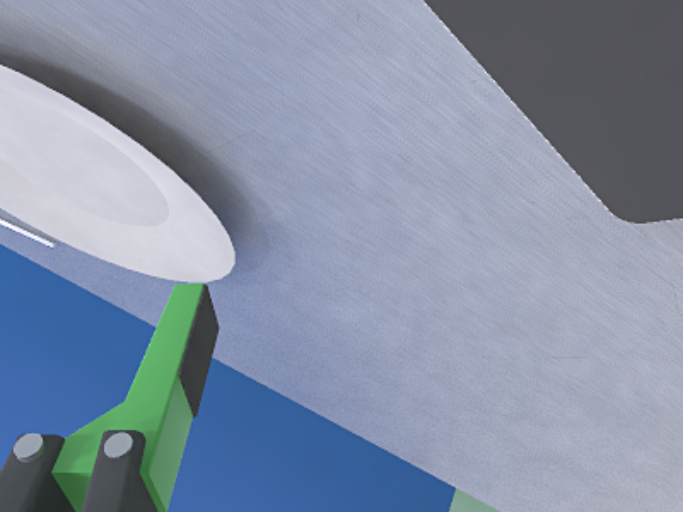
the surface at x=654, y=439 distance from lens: 0.438 m
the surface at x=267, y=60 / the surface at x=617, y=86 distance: 0.123 m
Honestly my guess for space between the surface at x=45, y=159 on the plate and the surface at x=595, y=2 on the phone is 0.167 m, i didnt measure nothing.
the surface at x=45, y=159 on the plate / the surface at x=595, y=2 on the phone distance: 0.329 m
